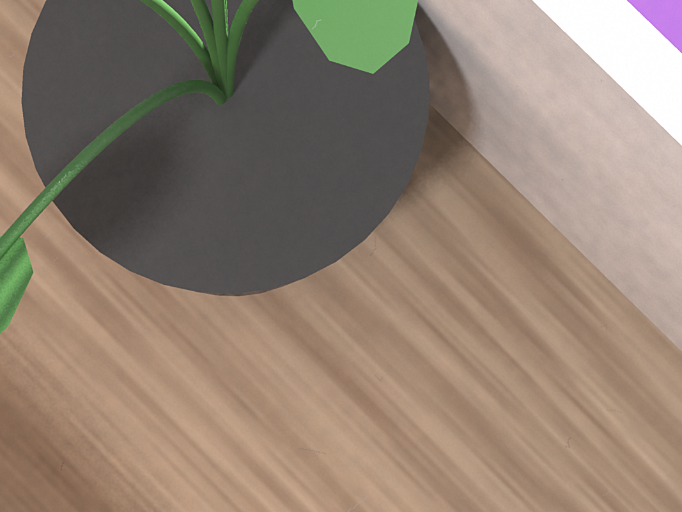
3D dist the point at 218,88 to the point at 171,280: 7 cm
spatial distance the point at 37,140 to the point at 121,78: 3 cm
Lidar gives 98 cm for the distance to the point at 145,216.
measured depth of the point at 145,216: 98 cm
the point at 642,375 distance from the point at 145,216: 21 cm
